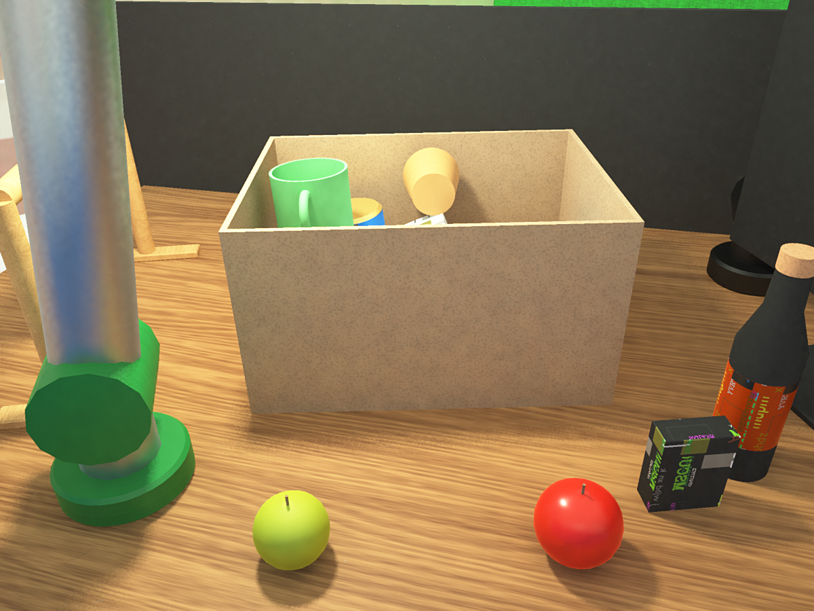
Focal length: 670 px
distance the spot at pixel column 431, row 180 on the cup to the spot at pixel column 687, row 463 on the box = 42 centimetres
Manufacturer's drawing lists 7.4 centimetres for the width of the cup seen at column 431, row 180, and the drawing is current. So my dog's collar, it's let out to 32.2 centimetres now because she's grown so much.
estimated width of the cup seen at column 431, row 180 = 7.4 centimetres
